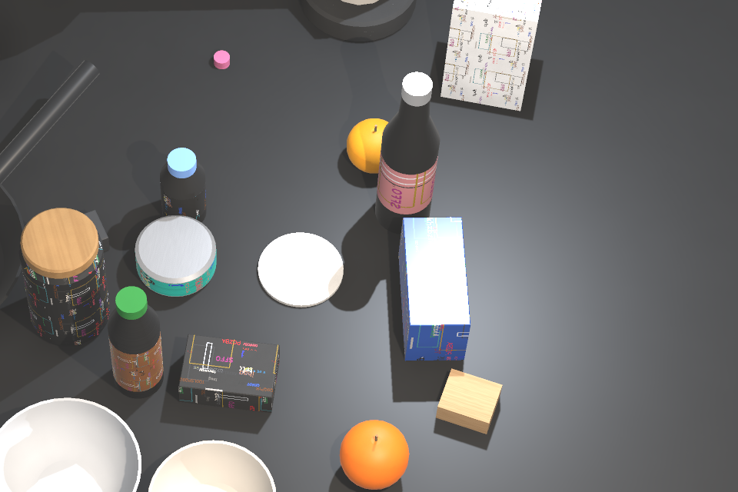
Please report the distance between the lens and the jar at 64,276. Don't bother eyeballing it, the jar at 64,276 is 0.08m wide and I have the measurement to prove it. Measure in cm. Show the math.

True size = 8.0 cm (given)
Opposite edges: (24, 283), (105, 269)
Apparent size = √((105 − 24)² + (283 − 269)²) = 82 px
Focal length ≈ 1990 px
Depth = focal length × true size ÷ apparent size = 1990 × 8.0 ÷ 82 = 194.1 cm
